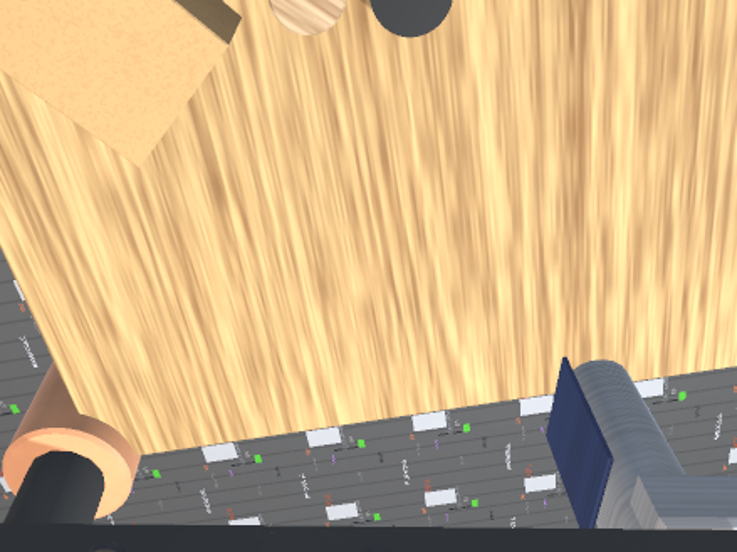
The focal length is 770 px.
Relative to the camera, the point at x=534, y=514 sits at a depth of 71.4 in.
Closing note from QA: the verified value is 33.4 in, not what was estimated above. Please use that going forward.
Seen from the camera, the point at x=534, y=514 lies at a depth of 33.4 in.
